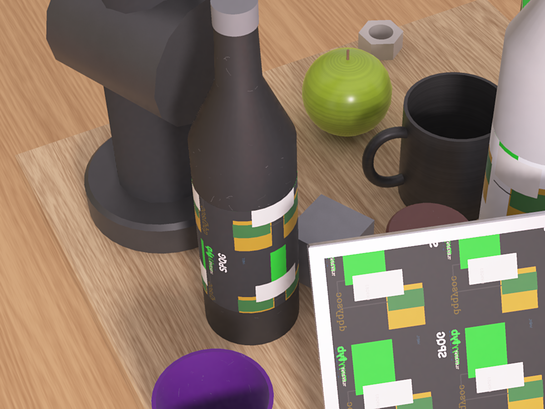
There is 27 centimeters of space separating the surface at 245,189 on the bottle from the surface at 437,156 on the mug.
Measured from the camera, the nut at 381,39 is 147 centimeters away.
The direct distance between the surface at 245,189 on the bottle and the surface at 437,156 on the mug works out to 27 centimeters.
